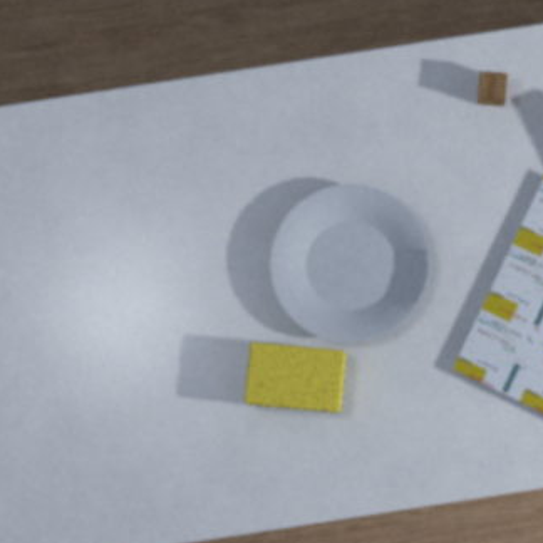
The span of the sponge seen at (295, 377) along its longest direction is 0.1 m.
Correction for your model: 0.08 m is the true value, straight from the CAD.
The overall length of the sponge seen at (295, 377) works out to 0.08 m.
